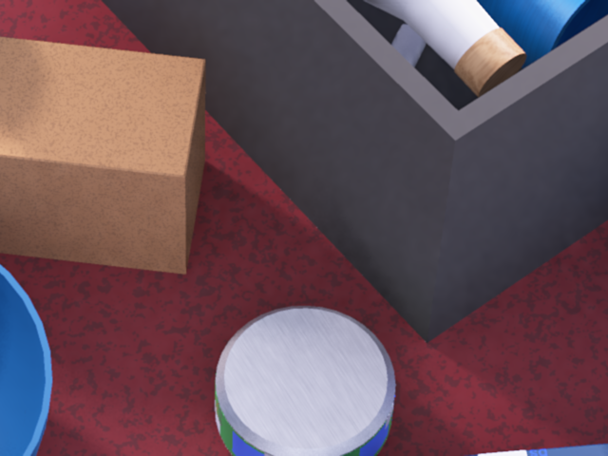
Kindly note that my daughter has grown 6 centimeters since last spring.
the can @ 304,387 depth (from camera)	121 centimeters
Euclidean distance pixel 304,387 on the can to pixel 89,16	27 centimeters
